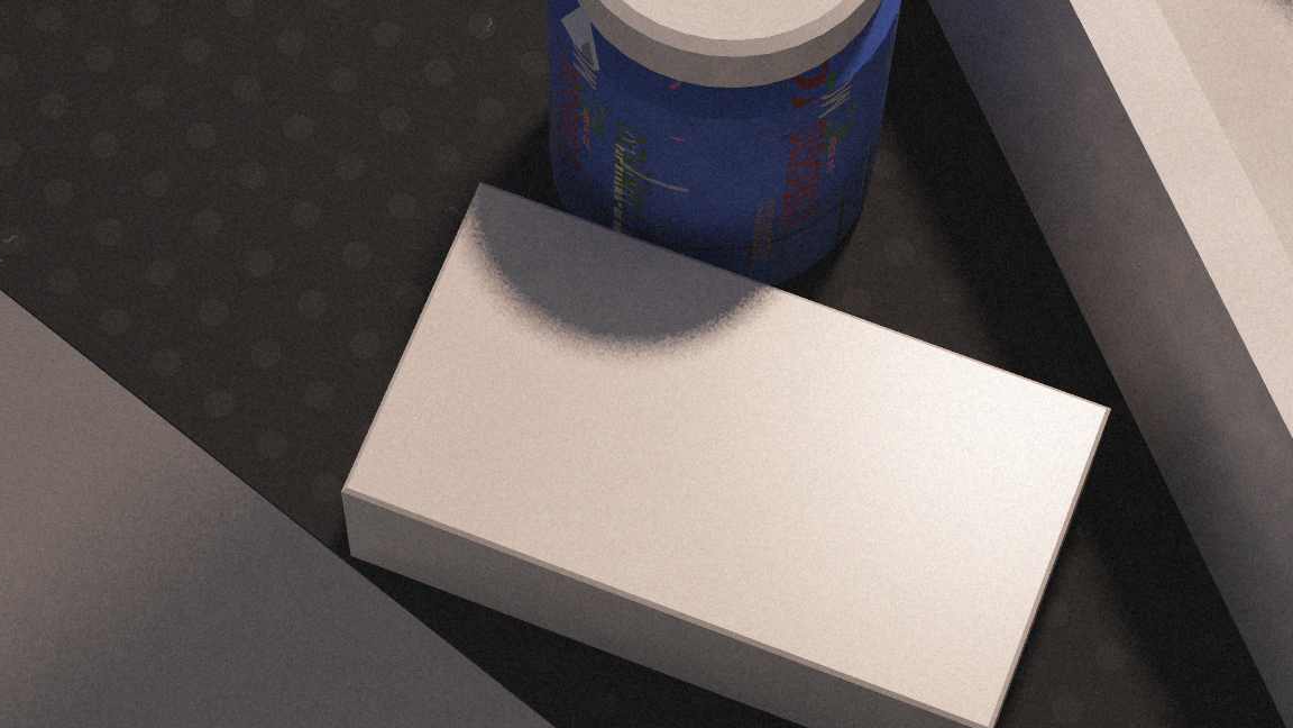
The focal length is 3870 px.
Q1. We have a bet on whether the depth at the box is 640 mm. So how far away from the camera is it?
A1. ~668 mm

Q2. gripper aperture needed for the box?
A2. ~71 mm

